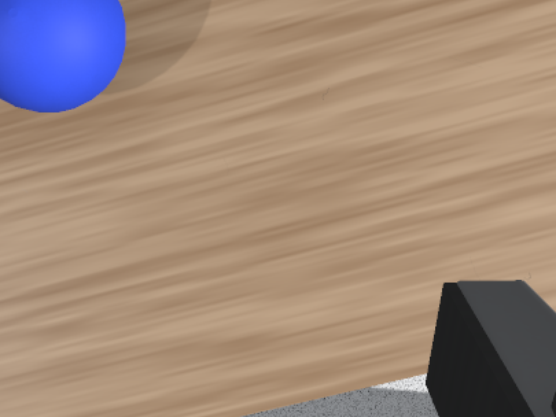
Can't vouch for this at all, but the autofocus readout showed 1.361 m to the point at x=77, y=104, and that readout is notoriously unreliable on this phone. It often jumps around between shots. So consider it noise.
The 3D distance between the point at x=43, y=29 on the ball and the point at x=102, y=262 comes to 0.115 m.
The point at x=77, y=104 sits 0.264 m from the camera.
